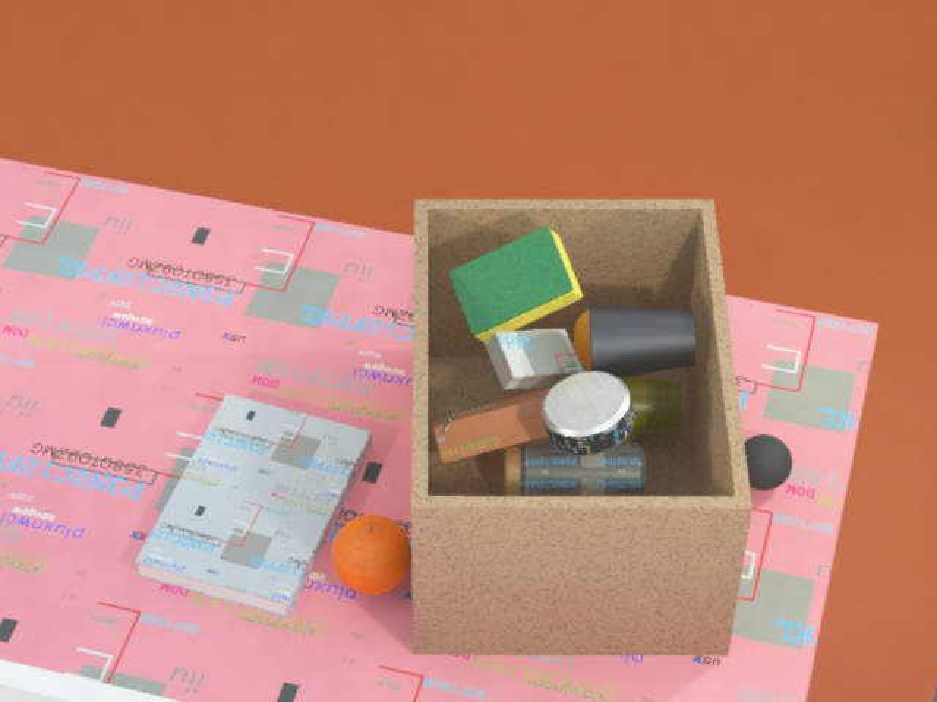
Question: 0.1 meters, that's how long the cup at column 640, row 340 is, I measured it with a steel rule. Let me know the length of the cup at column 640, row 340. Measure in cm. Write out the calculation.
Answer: Actual size = 10.0 cm, as given
There's nothing to calculate: the length is 10.0 cm.
